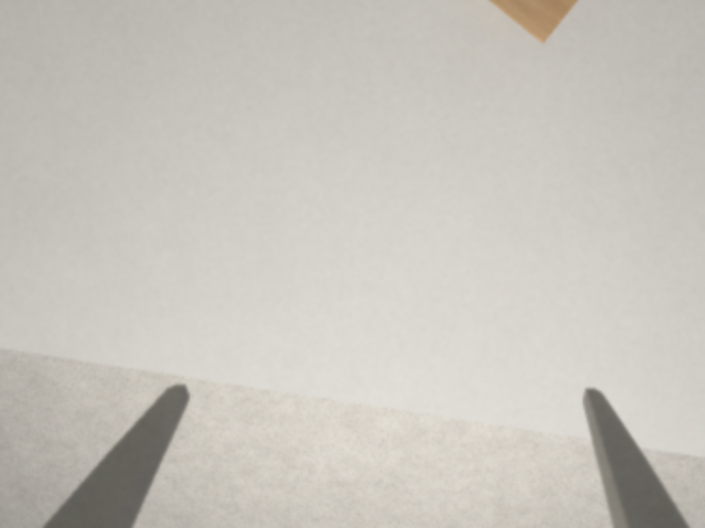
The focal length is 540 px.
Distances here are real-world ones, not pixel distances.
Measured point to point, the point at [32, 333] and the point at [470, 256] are 310 millimeters apart.
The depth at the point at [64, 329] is 411 millimeters.
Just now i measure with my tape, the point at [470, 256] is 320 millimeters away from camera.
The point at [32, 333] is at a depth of 417 millimeters.
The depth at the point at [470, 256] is 320 millimeters.
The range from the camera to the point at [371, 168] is 297 millimeters.
